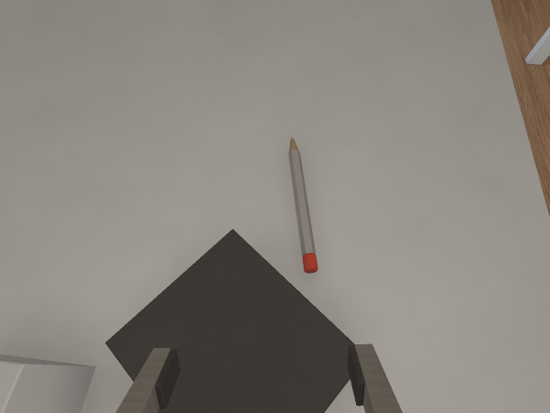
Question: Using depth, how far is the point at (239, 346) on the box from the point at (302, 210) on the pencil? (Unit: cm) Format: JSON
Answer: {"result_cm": 10.6}

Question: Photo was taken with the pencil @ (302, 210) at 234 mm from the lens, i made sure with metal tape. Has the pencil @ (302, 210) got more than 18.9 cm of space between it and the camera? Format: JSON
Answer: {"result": true}

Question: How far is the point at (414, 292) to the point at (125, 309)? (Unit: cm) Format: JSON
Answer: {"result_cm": 19.3}

